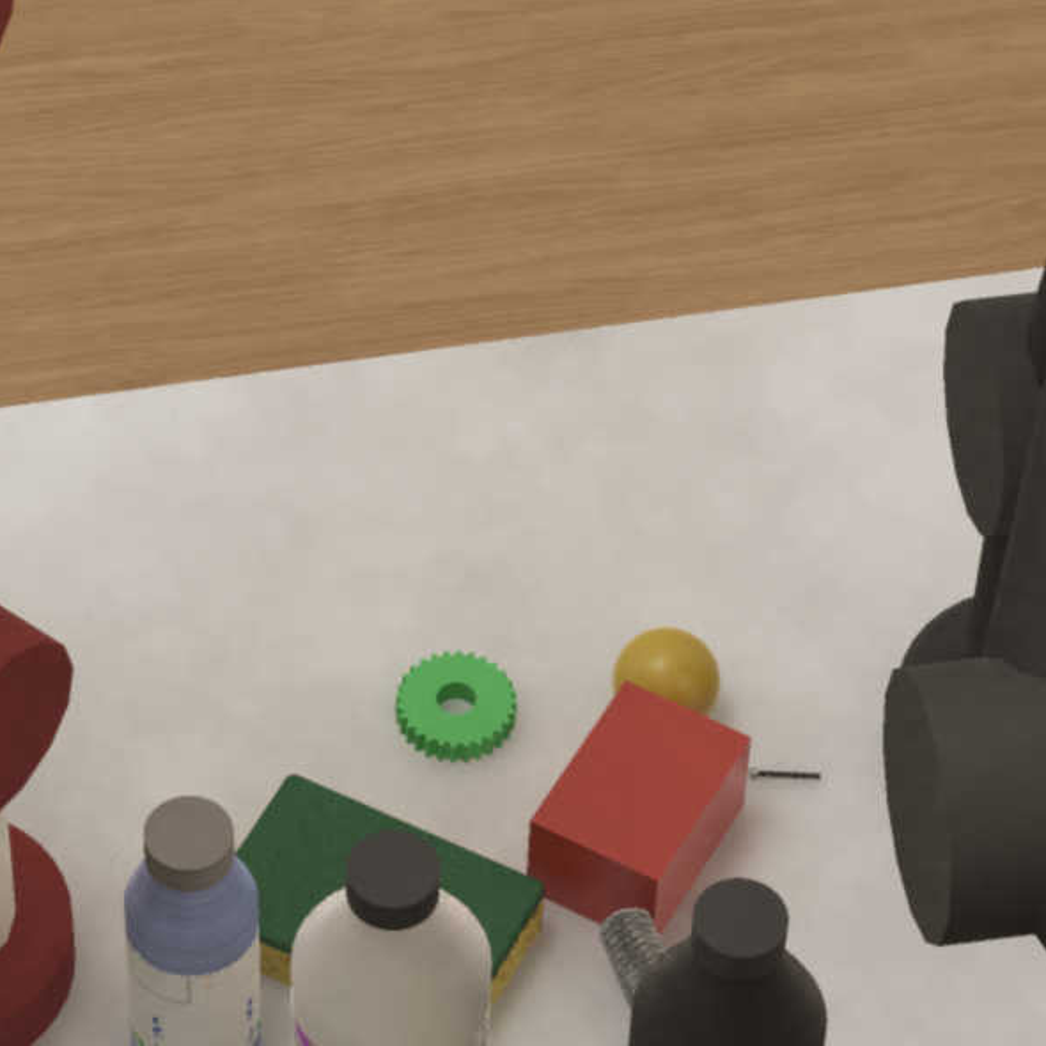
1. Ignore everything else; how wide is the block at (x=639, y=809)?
0.06 m.
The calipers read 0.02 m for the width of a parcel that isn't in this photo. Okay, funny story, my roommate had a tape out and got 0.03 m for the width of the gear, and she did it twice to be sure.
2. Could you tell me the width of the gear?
0.03 m.
